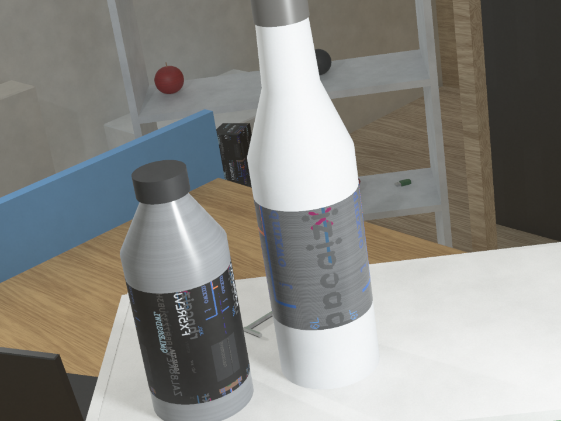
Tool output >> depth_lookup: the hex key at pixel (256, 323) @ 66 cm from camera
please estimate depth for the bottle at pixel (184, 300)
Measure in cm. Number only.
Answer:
55
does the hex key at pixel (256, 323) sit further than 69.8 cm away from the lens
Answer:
no
